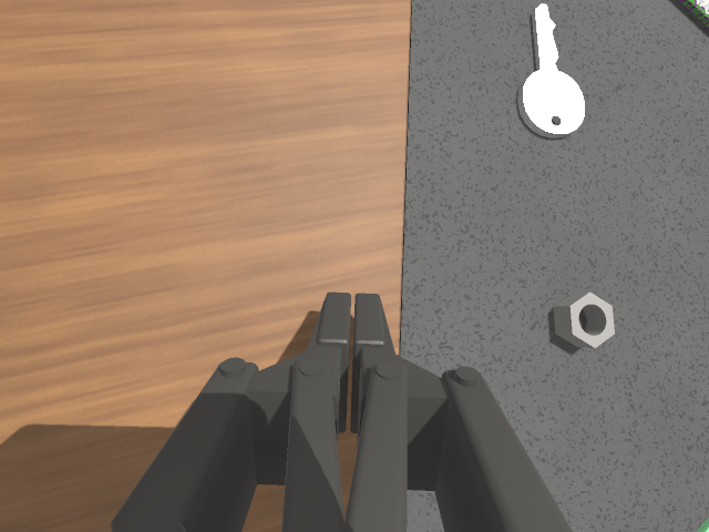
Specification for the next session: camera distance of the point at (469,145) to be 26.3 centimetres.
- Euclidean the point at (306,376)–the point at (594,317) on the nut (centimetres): 11.2
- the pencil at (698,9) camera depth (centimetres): 16.6
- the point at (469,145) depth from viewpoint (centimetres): 14.1
